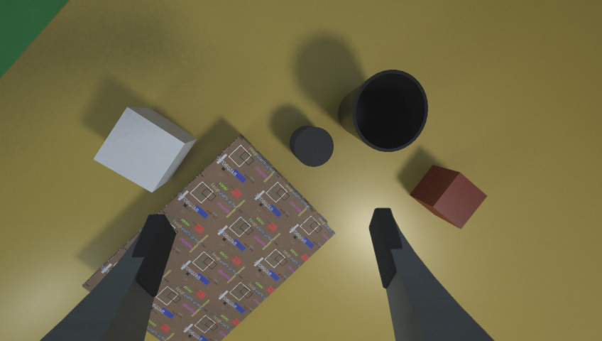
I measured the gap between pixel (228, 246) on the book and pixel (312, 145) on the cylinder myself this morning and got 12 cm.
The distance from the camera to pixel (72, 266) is 26.5 cm.
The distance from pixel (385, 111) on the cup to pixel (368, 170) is 6.4 cm.
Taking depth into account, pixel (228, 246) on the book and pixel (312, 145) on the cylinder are 12 cm apart.
